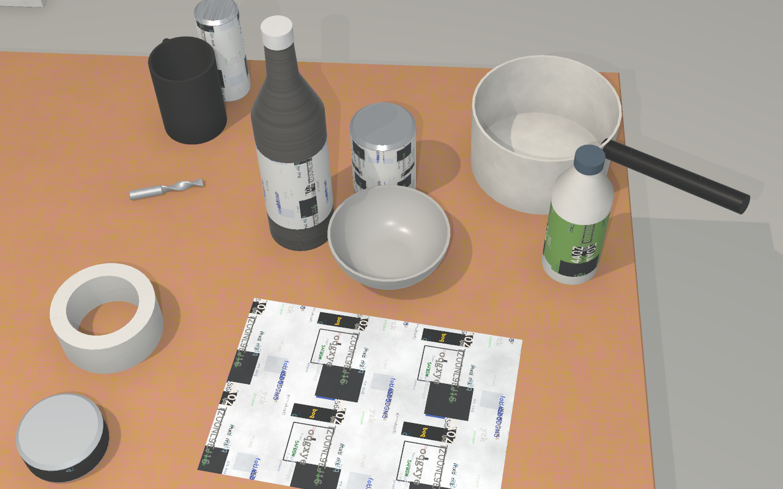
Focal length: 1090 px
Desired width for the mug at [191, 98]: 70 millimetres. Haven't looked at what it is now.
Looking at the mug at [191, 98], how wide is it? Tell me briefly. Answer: The mug at [191, 98] has a width of 75 millimetres.
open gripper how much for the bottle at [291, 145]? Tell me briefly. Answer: The true width of the bottle at [291, 145] is 74 millimetres.
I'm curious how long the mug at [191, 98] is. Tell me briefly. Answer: The true length of the mug at [191, 98], not its pixel size, is 131 millimetres.
